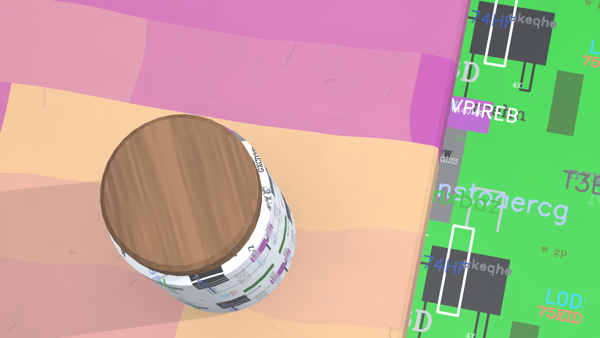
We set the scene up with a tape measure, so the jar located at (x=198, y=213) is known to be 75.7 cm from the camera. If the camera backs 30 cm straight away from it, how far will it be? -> 105.7 cm
